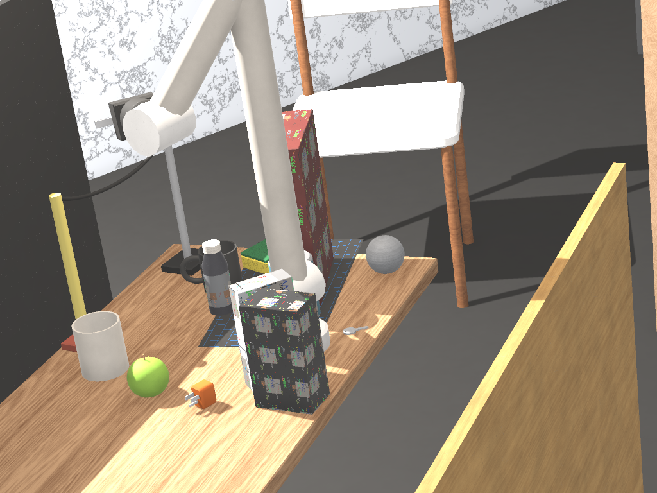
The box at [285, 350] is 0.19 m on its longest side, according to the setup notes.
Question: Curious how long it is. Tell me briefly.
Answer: 0.19 m, going by the figure you gave.

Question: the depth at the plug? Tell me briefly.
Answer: The depth is 2.47 m.

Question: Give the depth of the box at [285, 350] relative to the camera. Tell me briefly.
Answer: It's 2.39 m away.

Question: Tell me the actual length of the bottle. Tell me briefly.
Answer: 0.14 m end to end.

